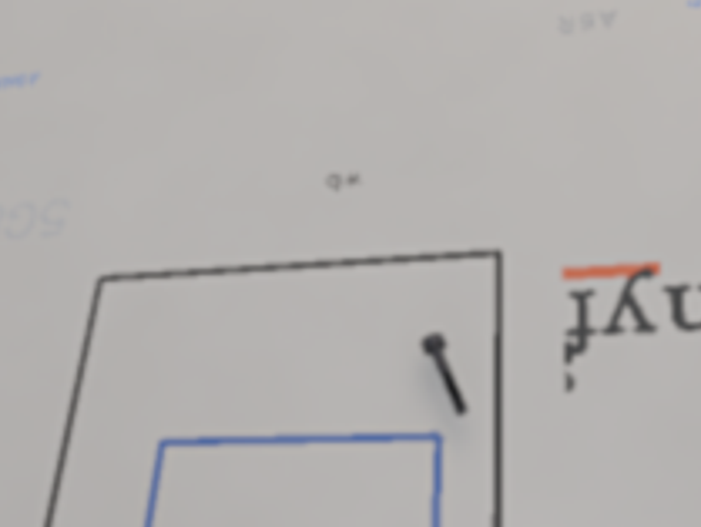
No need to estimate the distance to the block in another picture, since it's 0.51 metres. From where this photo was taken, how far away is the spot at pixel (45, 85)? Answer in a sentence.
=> Measured from the camera, the spot at pixel (45, 85) is 0.418 metres away.
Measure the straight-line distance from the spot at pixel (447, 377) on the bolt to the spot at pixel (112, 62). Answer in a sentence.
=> The segment joining the spot at pixel (447, 377) on the bolt and the spot at pixel (112, 62) has a length of 0.197 metres.
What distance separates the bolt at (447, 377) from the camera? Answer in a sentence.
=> The bolt at (447, 377) is at a depth of 0.307 metres.
